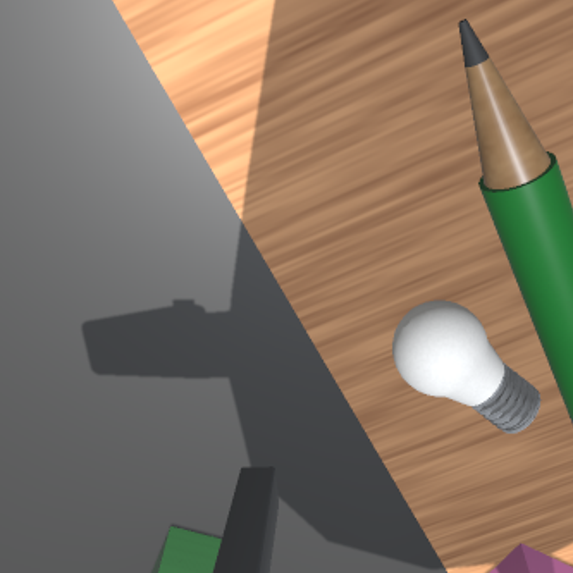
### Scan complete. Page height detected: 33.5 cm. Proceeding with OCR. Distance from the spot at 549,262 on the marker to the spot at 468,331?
2.4 cm

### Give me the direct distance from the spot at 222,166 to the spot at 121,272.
3.7 cm

